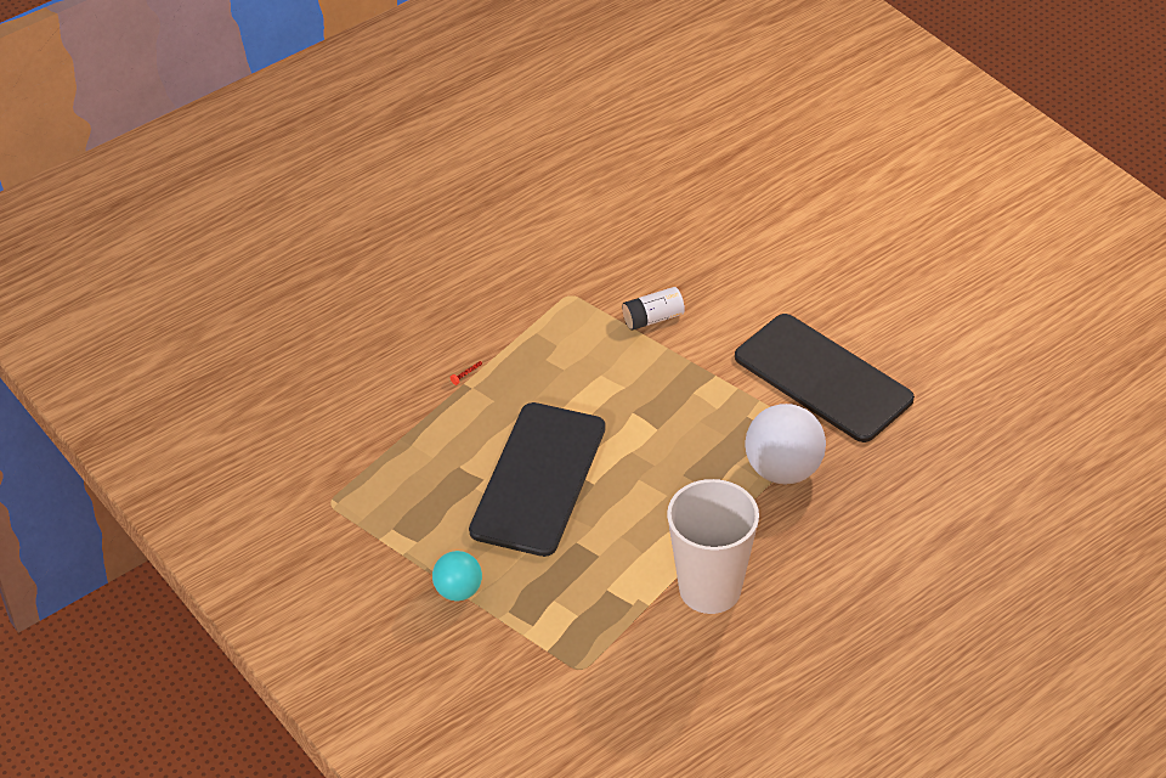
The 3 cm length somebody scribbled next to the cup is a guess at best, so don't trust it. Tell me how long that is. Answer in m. 0.11
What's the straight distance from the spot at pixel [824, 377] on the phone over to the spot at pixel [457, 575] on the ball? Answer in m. 0.39
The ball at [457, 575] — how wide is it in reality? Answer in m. 0.04
